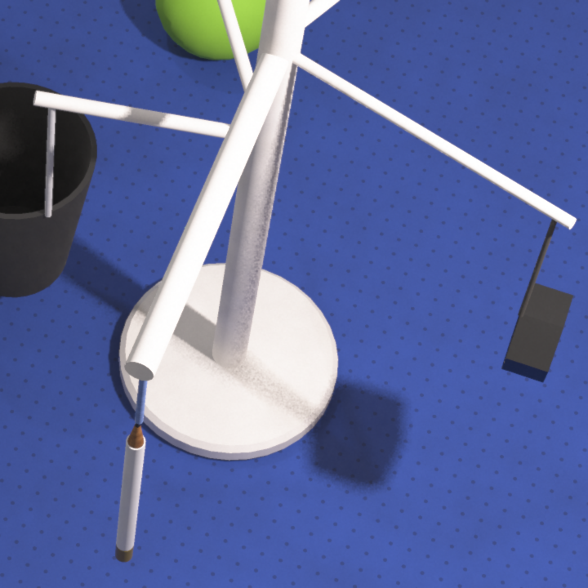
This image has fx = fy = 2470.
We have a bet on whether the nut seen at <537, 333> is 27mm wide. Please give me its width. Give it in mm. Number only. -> 21
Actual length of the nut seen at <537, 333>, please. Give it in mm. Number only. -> 42
